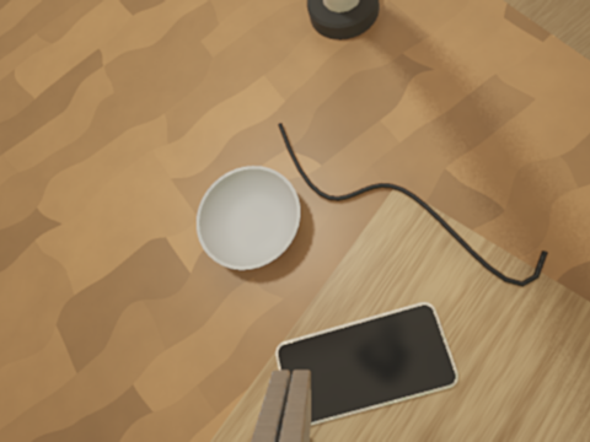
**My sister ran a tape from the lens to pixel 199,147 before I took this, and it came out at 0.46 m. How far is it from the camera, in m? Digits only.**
0.46

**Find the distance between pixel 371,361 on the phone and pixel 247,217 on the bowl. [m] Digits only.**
0.197

